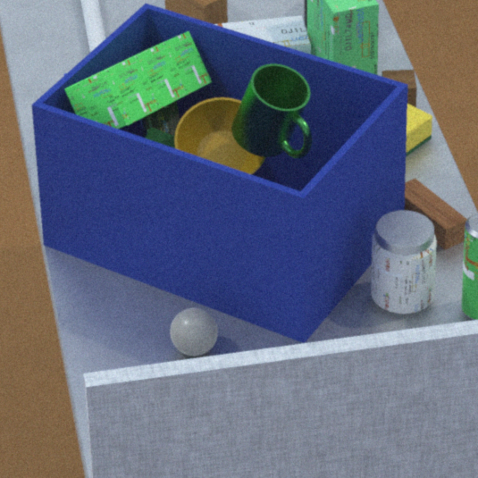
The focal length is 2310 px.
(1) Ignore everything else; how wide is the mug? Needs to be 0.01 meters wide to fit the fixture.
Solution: About 0.08 meters across.
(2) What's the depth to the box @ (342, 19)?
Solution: It's about 3.07 meters away.
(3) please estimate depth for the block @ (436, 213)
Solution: Maybe 2.91 meters.
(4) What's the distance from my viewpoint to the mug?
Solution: Close to 2.77 meters.
